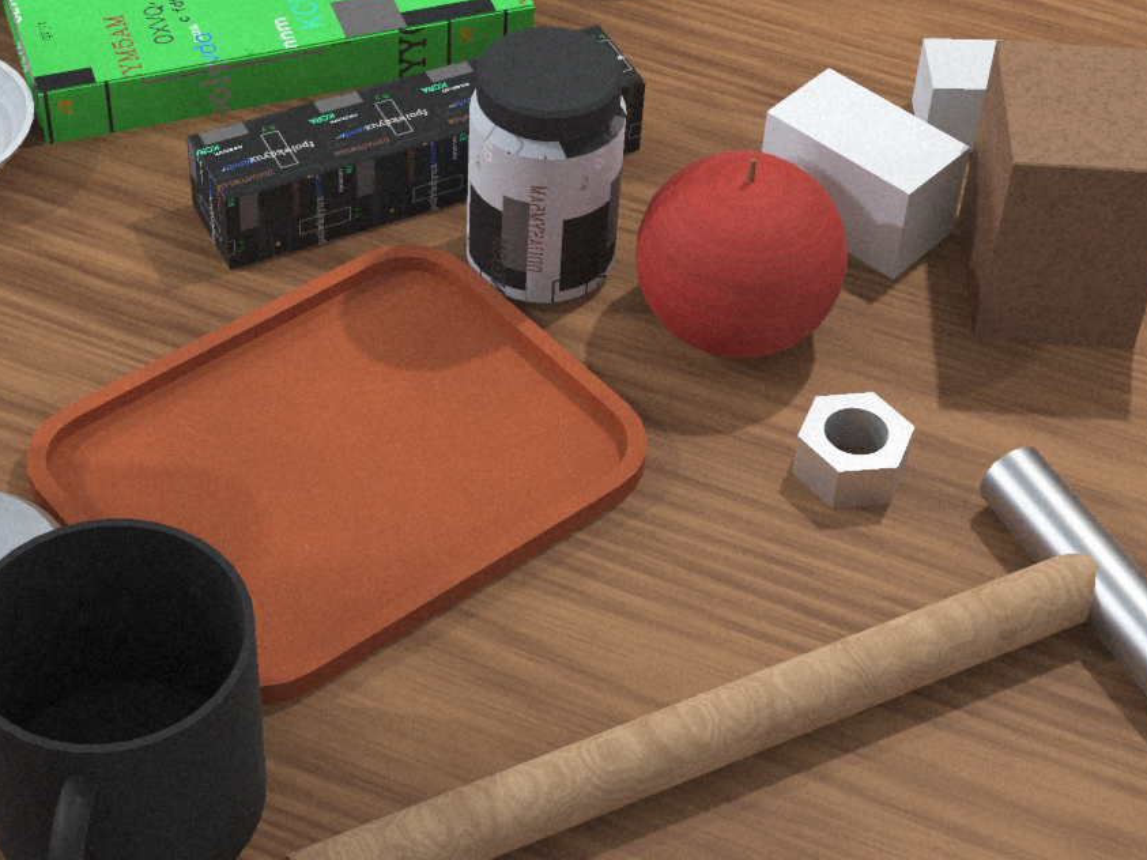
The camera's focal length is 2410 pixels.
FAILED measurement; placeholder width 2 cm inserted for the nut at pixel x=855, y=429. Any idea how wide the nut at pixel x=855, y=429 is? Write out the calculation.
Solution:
Depth ≈ 88.9 cm
Endpoints: (802, 429), (903, 470)
Size in the image = √((903 − 802)² + (470 − 429)²) = 109 px
True size = depth × size in the image / focal length = 88.9 × 109 / 2410 = 4.0 cm
